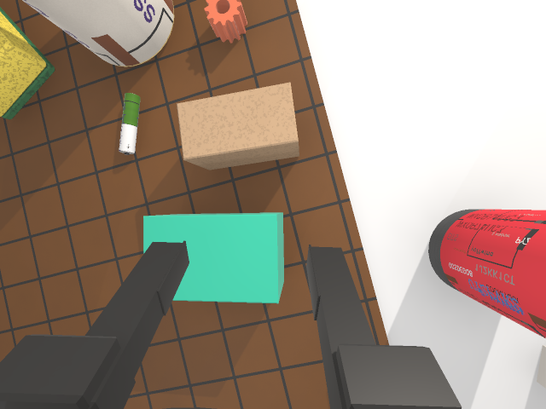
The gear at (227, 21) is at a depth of 0.17 m.
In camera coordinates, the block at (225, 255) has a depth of 0.14 m.
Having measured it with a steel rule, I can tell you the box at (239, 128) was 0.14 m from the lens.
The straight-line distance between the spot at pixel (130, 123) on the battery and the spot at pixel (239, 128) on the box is 0.098 m.
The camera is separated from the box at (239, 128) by 0.14 m.
